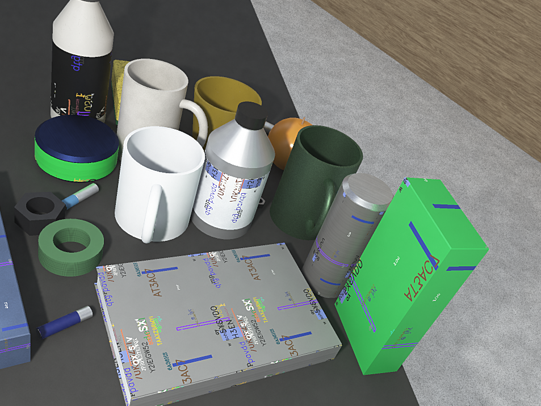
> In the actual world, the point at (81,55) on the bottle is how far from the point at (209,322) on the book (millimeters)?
328
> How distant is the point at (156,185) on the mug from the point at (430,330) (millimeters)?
1213
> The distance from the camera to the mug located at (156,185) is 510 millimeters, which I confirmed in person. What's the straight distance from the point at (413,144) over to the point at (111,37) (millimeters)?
1872
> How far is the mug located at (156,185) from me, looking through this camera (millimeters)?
510
